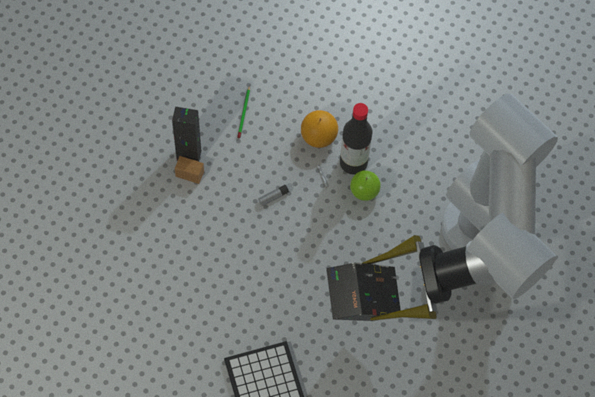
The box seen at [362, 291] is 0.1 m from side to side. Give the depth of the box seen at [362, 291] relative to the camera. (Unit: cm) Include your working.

Real size ≈ 10.0 cm (as stated)
Endpoints: (360, 263), (367, 320)
Size in pixels = √((367 − 360)² + (320 − 263)²) = 57 px
Focal length ≈ 1440 px
Distance from the camera = focal length × real size ÷ size in pixels = 1440 × 10.0 ÷ 57 = 252.6 cm
